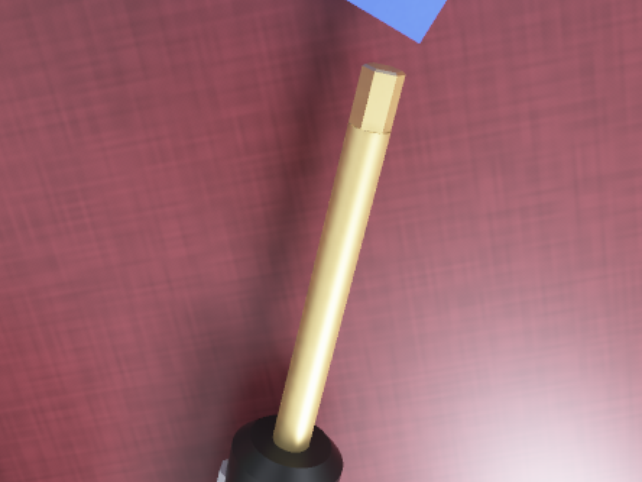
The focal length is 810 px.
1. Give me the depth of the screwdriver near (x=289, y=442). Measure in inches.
6.1 inches
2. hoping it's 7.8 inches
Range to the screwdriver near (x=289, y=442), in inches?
6.1 inches
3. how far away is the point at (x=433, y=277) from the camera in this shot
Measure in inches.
6.3 inches
